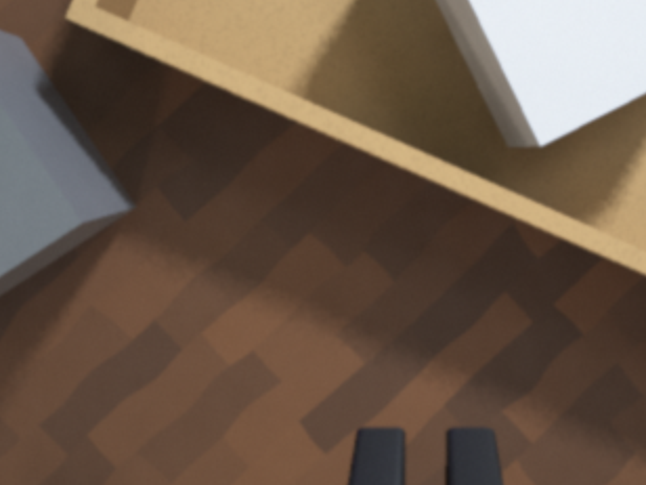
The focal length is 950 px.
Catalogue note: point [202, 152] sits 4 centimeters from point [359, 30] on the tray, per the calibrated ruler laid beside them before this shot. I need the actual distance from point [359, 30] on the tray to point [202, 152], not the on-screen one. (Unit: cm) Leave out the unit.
4

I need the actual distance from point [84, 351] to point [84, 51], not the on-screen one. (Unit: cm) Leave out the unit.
6

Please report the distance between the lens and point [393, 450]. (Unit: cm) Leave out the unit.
7

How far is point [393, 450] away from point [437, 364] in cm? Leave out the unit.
13

